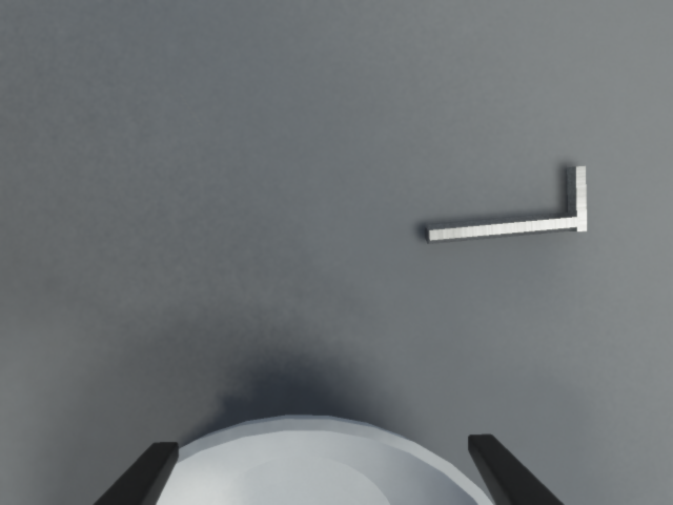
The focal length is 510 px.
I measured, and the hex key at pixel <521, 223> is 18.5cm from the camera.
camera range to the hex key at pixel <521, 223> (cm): 18.5
